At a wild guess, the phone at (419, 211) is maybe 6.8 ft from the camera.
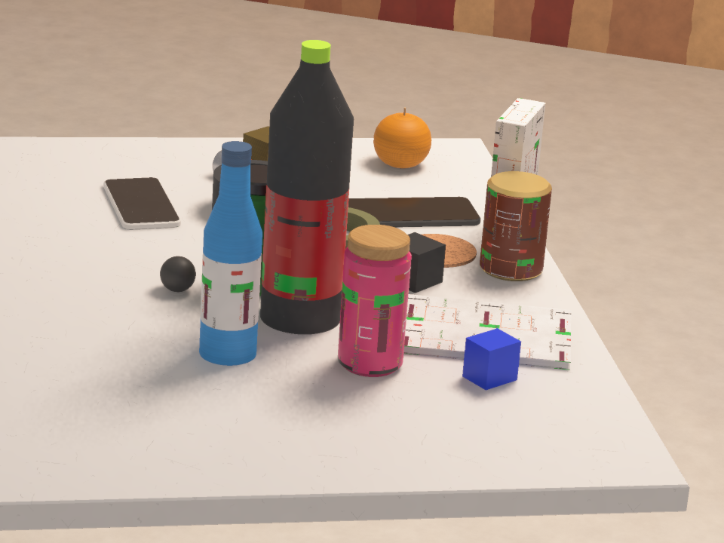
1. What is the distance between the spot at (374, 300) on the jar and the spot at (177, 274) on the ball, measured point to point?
0.9 ft
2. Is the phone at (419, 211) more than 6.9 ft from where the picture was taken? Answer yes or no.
yes
